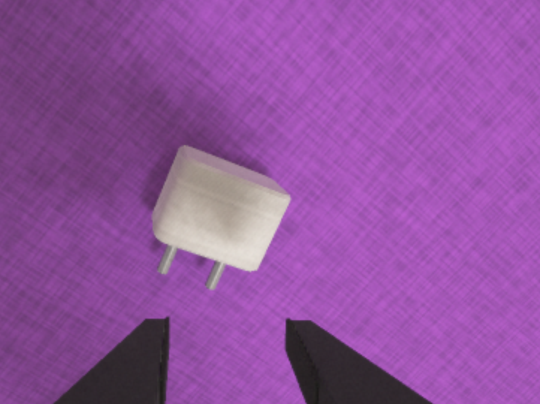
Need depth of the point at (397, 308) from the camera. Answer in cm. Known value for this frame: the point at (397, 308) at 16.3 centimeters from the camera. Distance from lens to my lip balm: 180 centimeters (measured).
16.3 centimeters.
